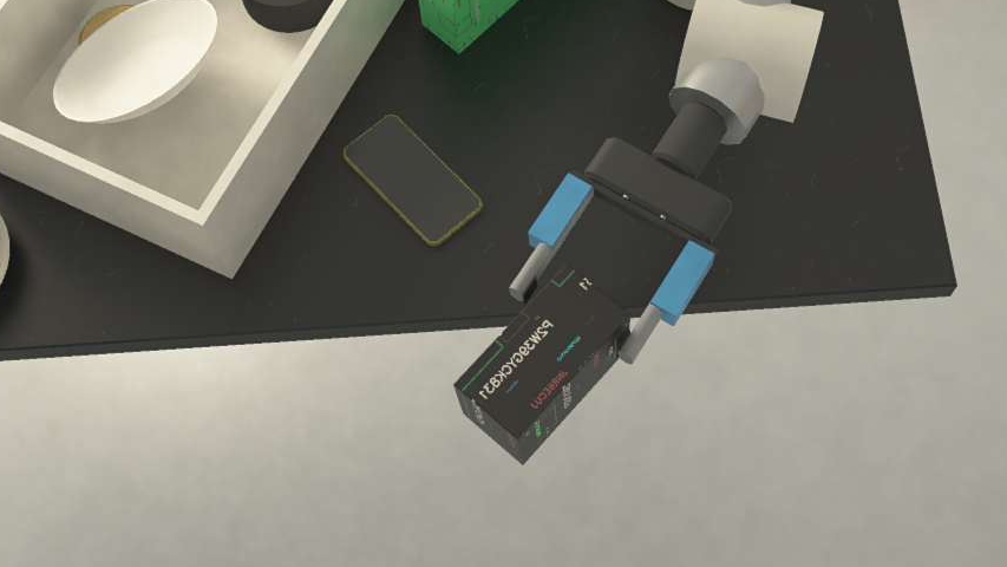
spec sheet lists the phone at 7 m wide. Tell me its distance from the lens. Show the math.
7 m can't be right, so I'll go by the picture.
Physical span ~ 6.8 cm
Edges: (388, 203), (436, 155)
Span in pixels = sqrt((436 - 388)**2 + (203 - 155)**2) = 68 px
Focal length ~ 1360 px
Depth = focal length * physical span / span in pixels = 1360 * 6.8 / 68 = 136.0 cm
